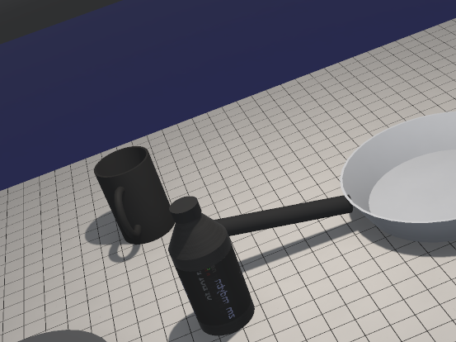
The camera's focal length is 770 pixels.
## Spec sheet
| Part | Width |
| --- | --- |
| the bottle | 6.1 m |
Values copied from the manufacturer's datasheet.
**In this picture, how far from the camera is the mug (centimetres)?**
98.5 cm

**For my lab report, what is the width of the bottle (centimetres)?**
About 6.1 cm, going by the photo. Is 6.1 m a typo?

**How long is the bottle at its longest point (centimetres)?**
15.6 cm

